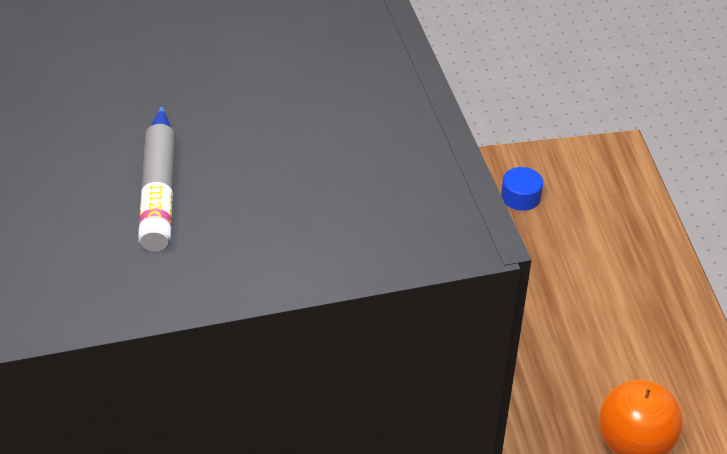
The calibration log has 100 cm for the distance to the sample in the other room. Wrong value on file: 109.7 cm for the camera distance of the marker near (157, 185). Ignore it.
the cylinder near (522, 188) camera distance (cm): 136.9
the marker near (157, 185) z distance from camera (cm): 71.6
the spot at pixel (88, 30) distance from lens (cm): 81.4
